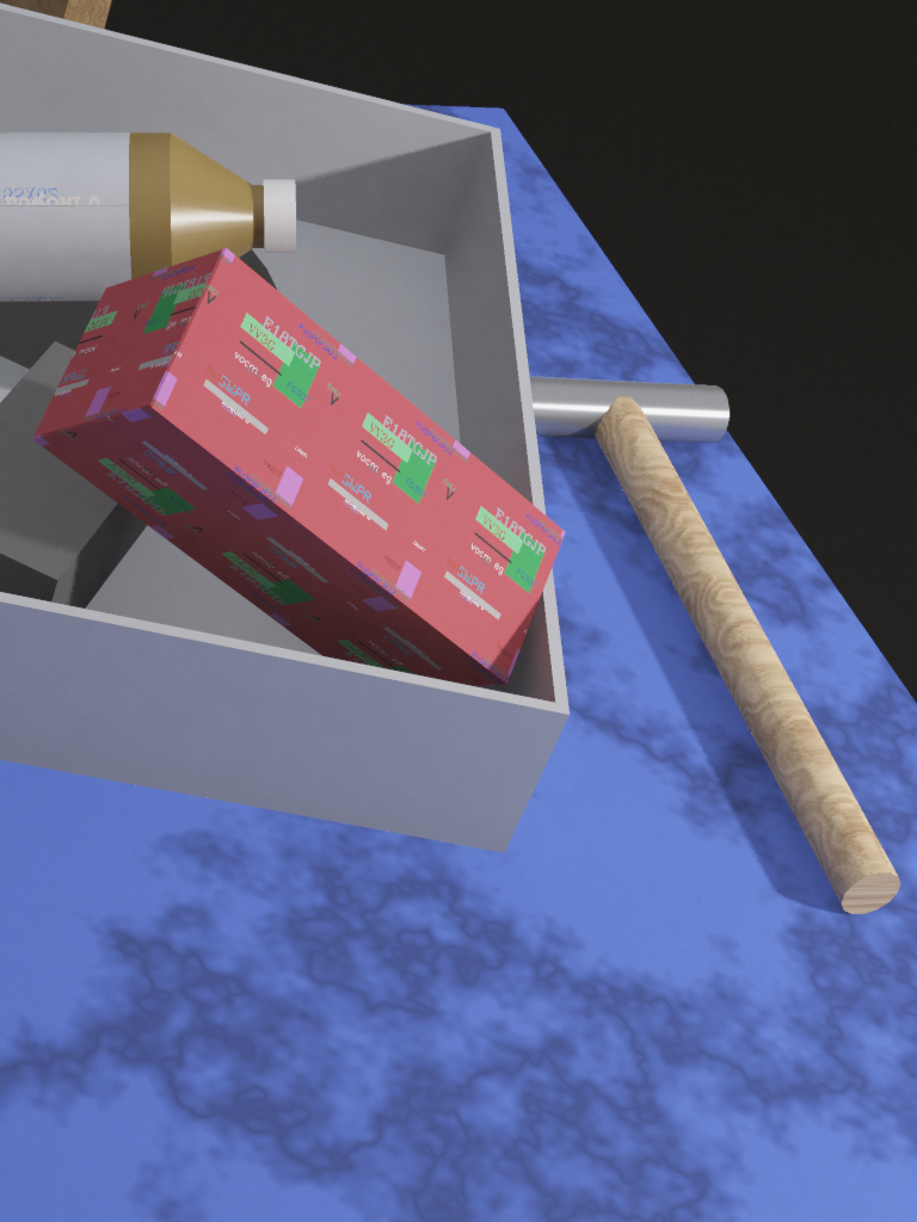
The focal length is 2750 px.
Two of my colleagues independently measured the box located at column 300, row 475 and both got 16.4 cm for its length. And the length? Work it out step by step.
True size = 16.4 cm, as given
No estimate is needed, so the answer is 16.4 cm.
